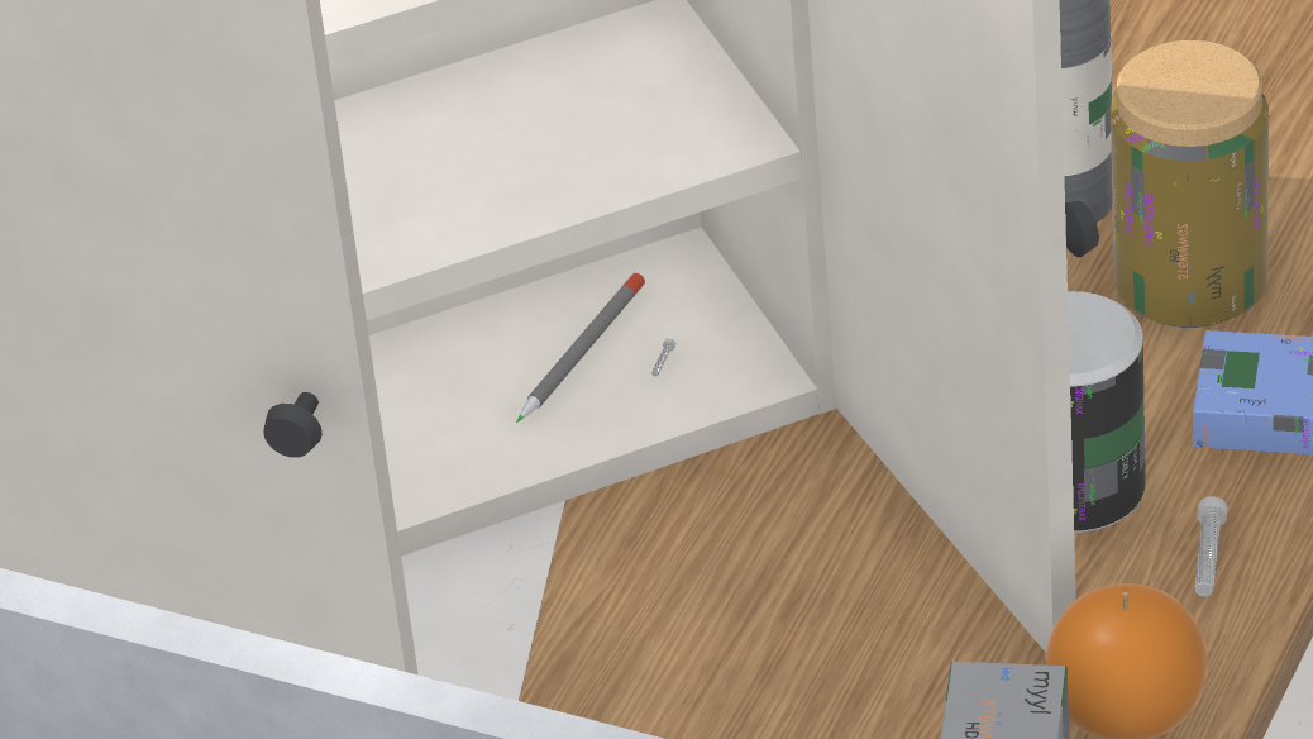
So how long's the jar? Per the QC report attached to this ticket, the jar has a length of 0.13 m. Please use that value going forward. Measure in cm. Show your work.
True size ≈ 13.0 cm (your figure)
There's nothing to calculate: the length is 13.0 cm.
